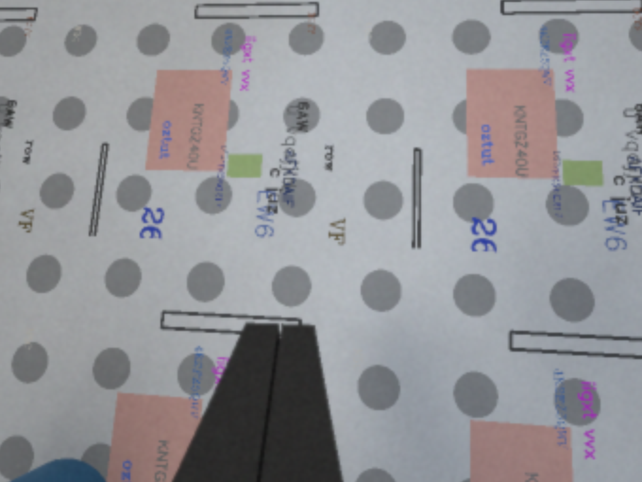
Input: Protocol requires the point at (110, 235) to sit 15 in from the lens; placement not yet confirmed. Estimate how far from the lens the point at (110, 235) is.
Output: 10.6 in
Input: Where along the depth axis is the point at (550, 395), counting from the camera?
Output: 9.4 in
